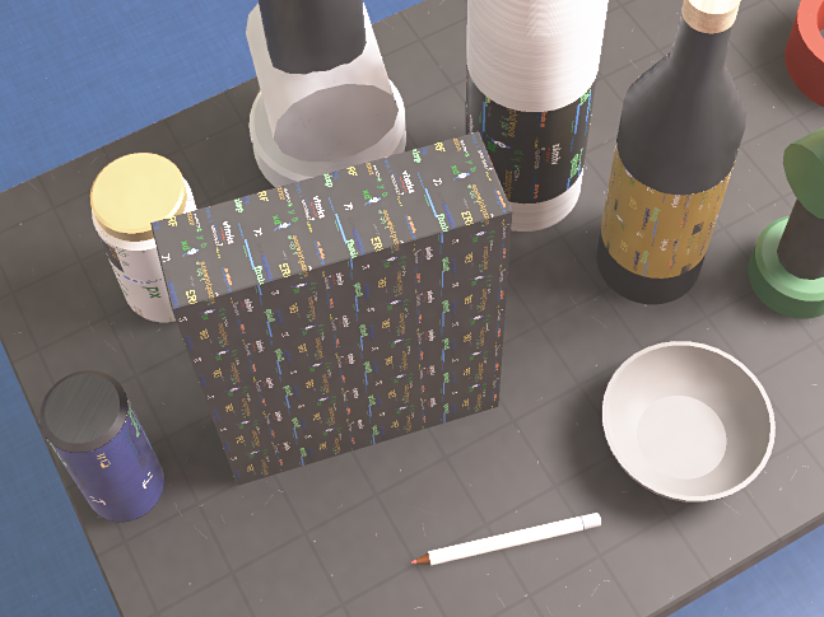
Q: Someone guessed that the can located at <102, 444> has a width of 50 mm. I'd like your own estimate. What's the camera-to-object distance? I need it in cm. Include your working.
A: Physical size ≈ 5.0 cm
Edges: (65, 465), (142, 427)
Size in pixels = √((142 − 65)² + (465 − 427)²) = 86 px
Focal length ≈ 1390 px
Depth = focal length × physical size ÷ size in pixels = 1390 × 5.0 ÷ 86 = 80.8 cm
